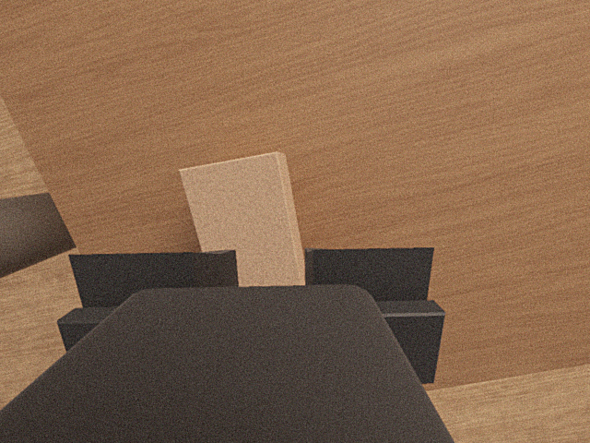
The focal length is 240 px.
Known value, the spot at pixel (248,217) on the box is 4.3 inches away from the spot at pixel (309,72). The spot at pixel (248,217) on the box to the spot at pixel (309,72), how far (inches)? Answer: 4.3
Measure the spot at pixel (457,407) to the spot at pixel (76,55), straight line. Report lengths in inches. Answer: 64.3
